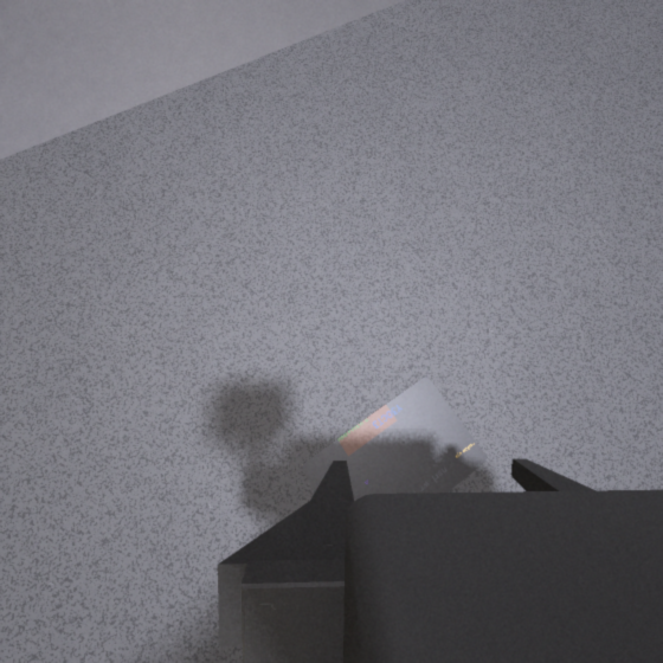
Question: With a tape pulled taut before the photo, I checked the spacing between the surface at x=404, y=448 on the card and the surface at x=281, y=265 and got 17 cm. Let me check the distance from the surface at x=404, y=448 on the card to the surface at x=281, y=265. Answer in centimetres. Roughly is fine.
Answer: 17 cm

